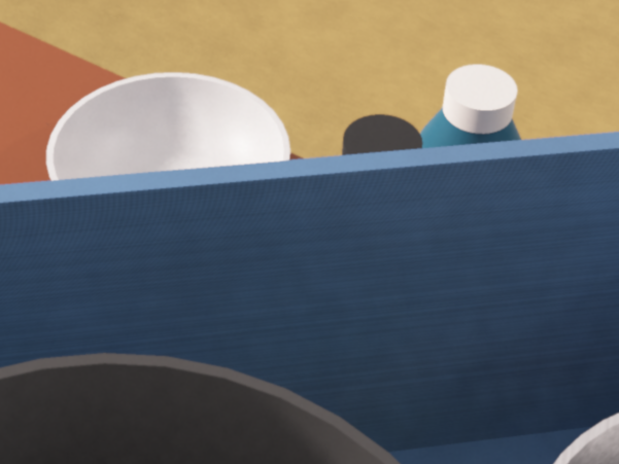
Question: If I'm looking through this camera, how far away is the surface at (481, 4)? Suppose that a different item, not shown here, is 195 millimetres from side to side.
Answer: Around 1871 millimetres.

